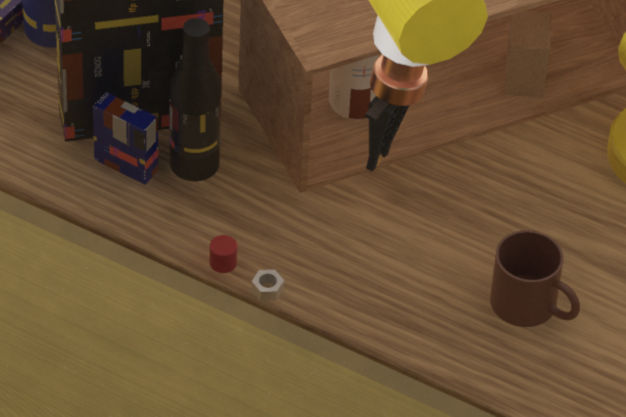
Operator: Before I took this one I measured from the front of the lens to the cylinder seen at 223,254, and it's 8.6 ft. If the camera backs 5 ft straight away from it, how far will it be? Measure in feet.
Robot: 13.6 ft
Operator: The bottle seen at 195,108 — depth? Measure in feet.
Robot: 8.7 ft
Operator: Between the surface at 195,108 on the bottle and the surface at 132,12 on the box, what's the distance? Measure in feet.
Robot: 0.3 ft
